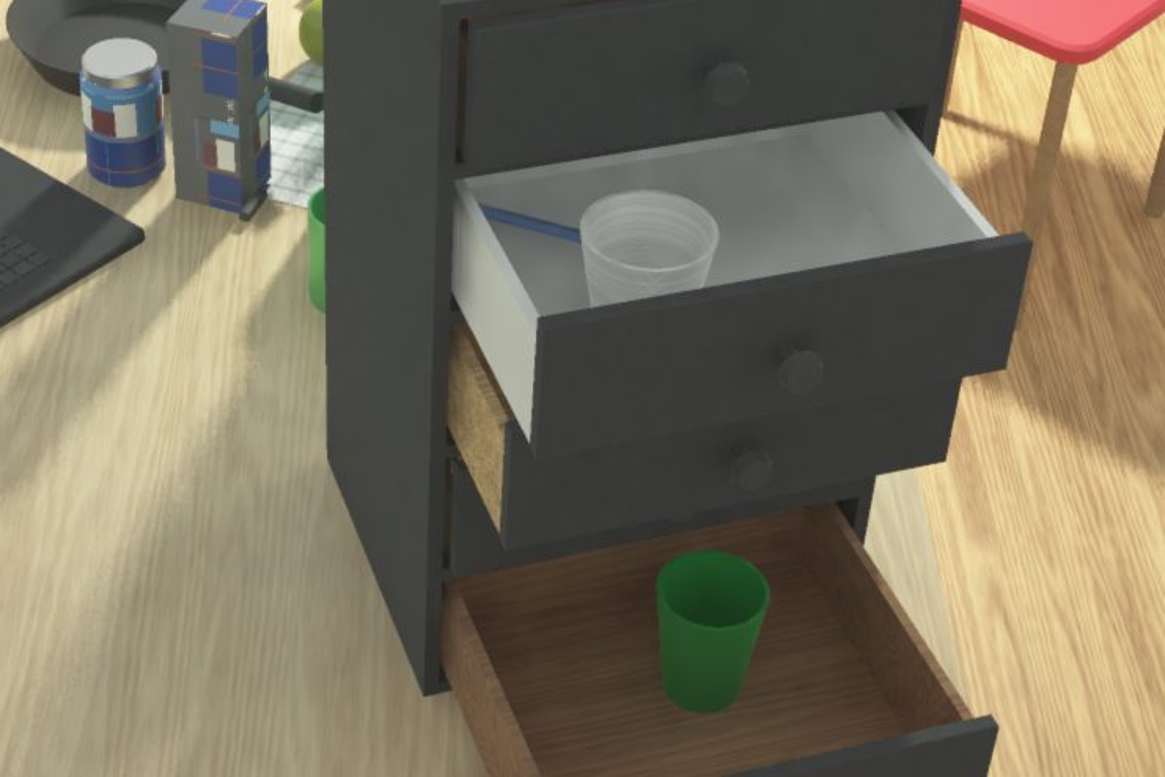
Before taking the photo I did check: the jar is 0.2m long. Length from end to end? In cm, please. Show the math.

Real span: about 20.0 cm (as stated)
No estimate is needed, so the answer is 20.0 cm.
